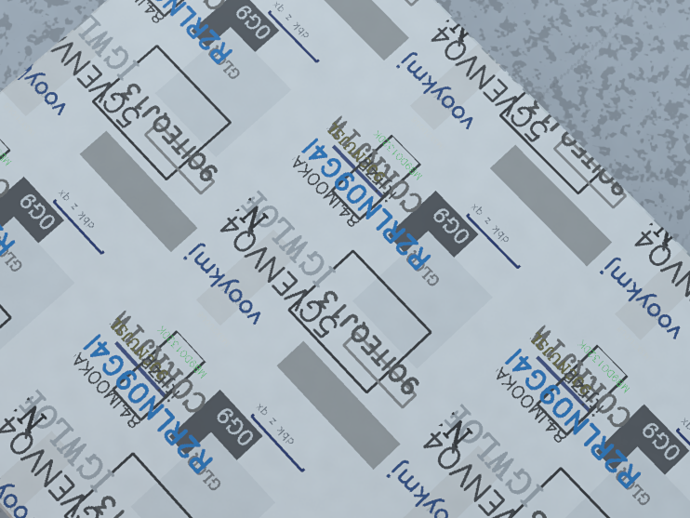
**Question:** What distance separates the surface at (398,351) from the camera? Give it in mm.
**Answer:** 381 millimeters

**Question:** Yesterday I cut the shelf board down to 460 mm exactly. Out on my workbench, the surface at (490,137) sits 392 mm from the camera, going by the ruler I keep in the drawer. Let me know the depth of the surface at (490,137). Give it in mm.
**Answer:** 392 millimeters

